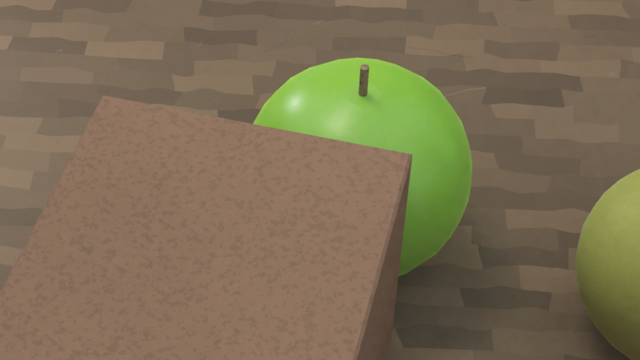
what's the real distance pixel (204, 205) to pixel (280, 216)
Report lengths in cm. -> 1.9cm
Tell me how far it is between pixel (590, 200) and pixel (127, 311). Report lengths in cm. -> 19.2cm
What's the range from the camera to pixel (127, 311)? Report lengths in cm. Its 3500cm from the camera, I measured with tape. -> 3500cm can't be right. It looks like about 29.1cm.
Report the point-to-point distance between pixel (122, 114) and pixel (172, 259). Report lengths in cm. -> 5.1cm
